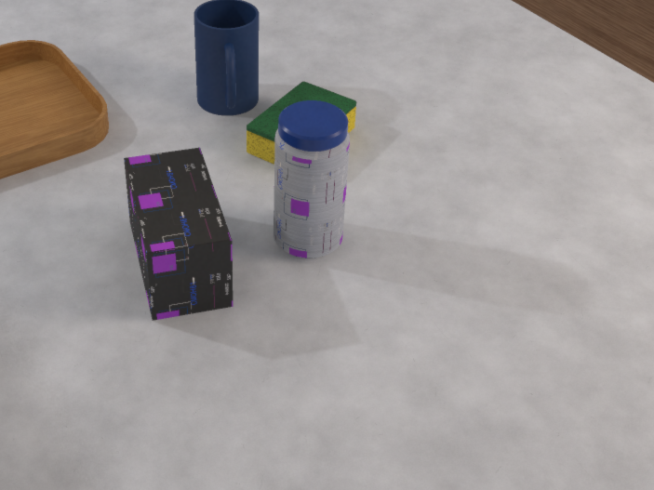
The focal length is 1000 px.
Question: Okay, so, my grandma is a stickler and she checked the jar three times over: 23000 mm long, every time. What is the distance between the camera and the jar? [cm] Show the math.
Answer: 23000 mm can't be right, so I'll go by the picture.
True size: about 14.3 cm
Edges: (306, 258), (314, 101)
Size in pixels = sqrt((314 - 306)^2 + (258 - 101)^2) = 157 px
Depth = focal length * true size / size in pixels = 1000 * 14.3 / 157 = 91.1 cm
